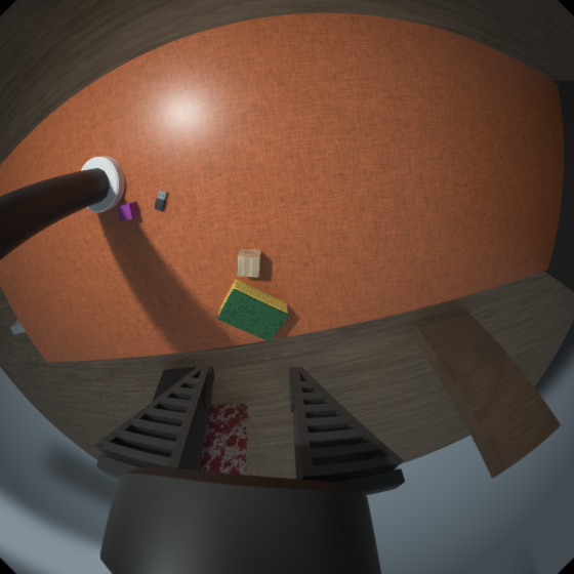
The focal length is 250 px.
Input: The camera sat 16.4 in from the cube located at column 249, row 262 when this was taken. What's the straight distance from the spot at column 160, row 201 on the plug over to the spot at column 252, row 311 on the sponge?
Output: 10.5 in
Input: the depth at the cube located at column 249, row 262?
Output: 16.4 in
